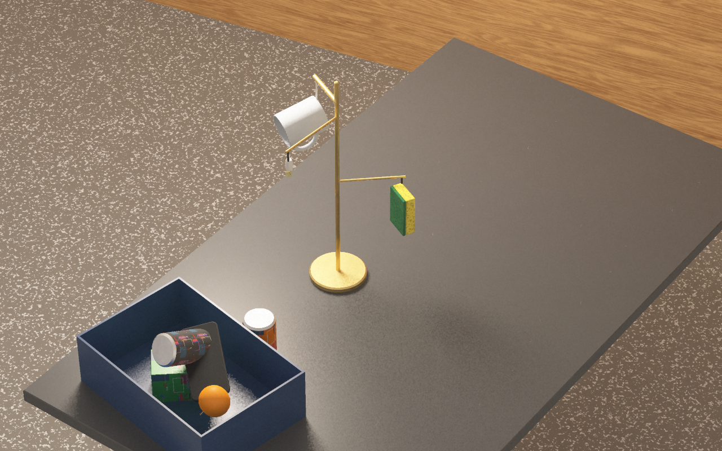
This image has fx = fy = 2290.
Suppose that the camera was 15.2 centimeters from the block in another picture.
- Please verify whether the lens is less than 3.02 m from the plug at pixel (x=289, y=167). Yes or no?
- No.
